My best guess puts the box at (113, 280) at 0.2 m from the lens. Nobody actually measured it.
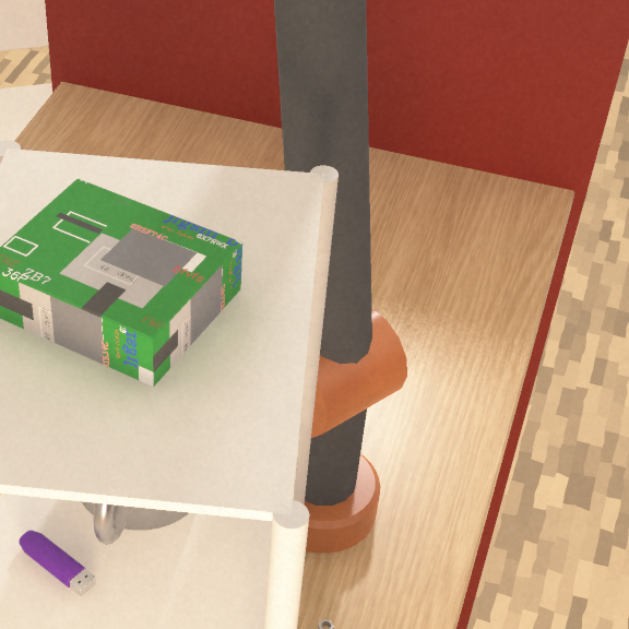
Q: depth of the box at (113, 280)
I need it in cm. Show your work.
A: Physical span ≈ 9.4 cm
Opposite edges: (16, 233), (211, 320)
Span in pixels = √((211 − 16)² + (320 − 233)²) = 214 px
Focal length ≈ 1310 px
Distance from the camera = focal length × physical span / span in pixels = 1310 × 9.4 / 214 = 57.5 cm
